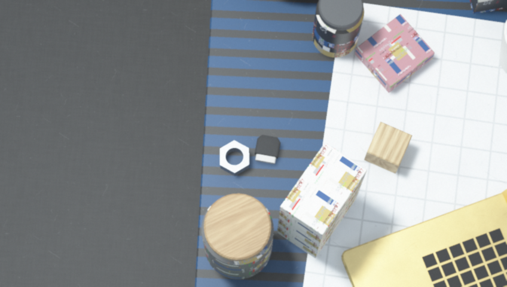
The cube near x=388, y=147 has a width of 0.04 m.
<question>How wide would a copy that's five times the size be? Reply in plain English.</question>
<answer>Going by the figure you gave, it's 0.2 m.</answer>
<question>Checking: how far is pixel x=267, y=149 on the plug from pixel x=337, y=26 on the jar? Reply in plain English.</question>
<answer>0.17 m</answer>
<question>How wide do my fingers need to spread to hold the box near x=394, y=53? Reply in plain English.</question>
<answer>0.07 m</answer>
